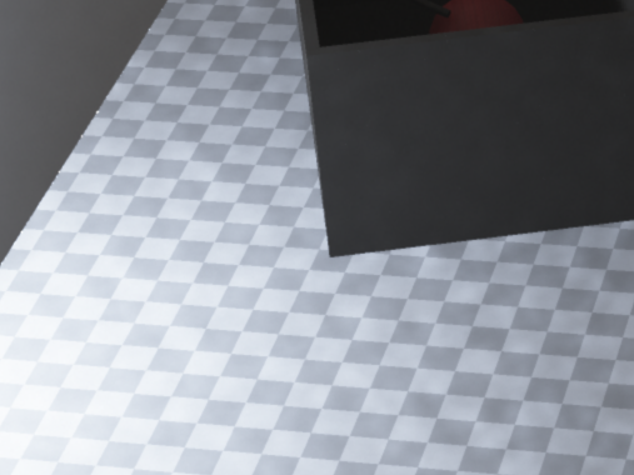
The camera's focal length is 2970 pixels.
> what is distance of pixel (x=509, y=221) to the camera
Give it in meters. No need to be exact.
around 2.2 m
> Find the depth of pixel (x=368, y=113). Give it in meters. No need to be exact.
around 2.1 m
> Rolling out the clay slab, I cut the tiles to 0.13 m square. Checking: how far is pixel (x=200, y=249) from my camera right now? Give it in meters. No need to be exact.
around 2.2 m
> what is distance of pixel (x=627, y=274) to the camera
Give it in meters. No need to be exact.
around 2.1 m
